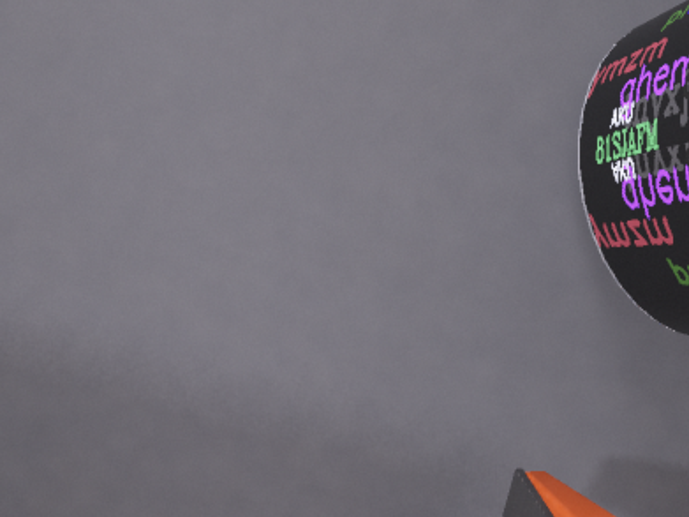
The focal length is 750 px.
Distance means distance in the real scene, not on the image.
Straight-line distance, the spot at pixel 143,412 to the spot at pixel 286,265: 3.5 centimeters.
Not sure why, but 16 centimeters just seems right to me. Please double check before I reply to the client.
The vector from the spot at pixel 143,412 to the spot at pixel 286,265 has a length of 3.5 centimeters.
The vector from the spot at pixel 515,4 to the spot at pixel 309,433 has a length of 9 centimeters.
